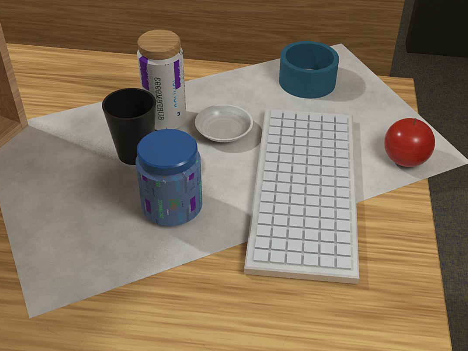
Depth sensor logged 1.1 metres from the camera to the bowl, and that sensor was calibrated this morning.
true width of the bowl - 0.099 metres.
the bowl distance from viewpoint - 1.1 metres.
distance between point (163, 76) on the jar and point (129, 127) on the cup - 0.108 metres.
